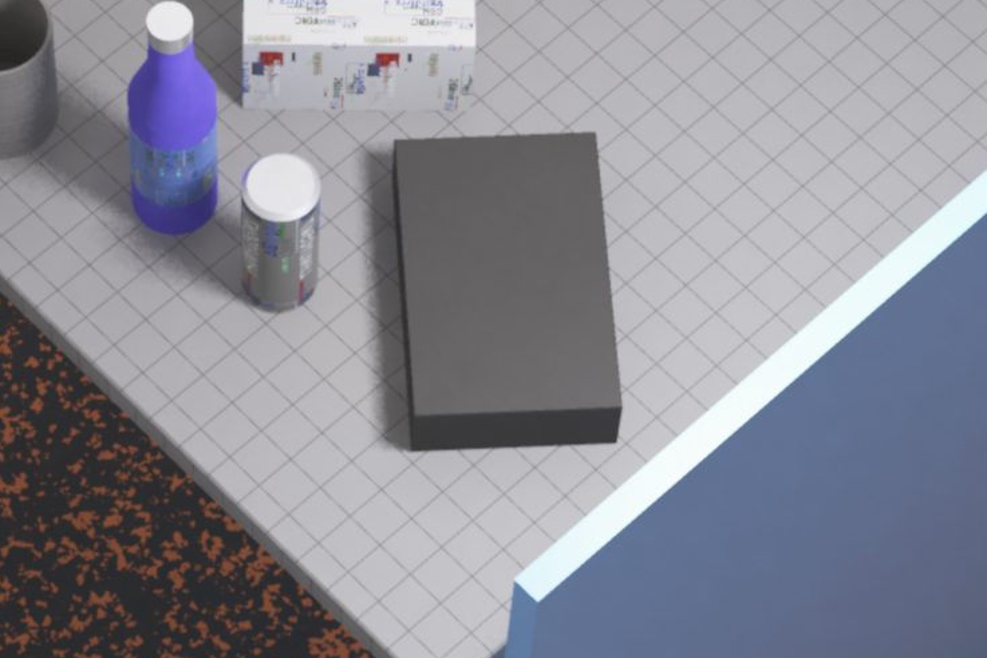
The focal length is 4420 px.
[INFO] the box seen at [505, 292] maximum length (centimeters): 22
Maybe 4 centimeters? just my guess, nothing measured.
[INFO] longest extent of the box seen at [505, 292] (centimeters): 22
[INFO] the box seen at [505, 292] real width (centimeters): 14
